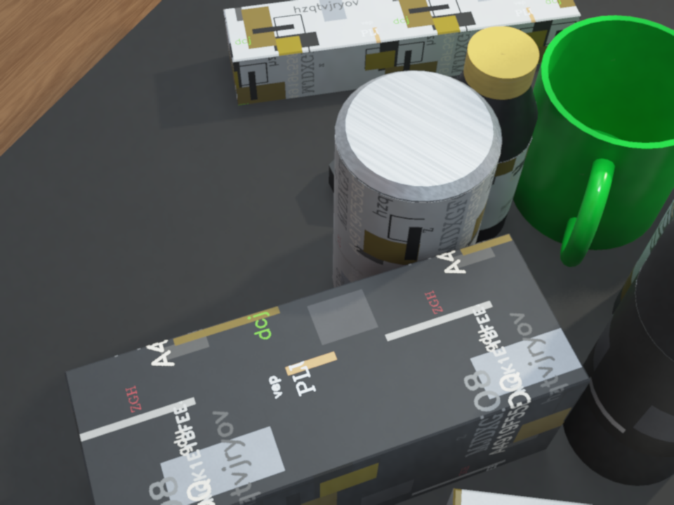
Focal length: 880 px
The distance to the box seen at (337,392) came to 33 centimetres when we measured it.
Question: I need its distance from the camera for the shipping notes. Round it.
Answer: 33 centimetres

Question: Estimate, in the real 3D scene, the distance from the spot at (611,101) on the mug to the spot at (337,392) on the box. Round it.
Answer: 25 centimetres

